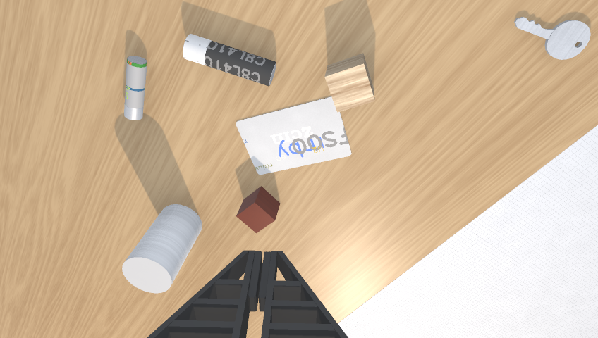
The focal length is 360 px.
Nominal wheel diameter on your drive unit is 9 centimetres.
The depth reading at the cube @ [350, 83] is 24 centimetres.
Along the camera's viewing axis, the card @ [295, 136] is 30 centimetres out.
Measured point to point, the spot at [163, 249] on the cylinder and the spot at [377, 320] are 134 centimetres apart.
